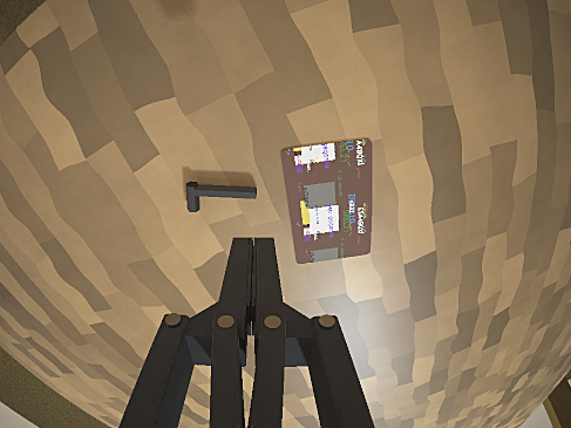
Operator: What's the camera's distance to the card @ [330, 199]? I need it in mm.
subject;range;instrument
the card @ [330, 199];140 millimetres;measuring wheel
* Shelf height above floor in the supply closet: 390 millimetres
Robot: 140 millimetres
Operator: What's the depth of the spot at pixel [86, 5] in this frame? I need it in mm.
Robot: 86 millimetres
